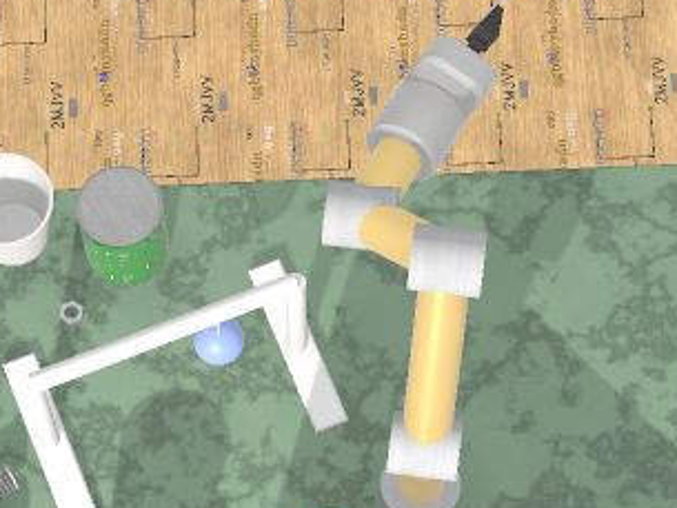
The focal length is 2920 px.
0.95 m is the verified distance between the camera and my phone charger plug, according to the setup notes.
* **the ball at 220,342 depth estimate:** 2.44 m.
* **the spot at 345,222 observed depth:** 2.3 m.
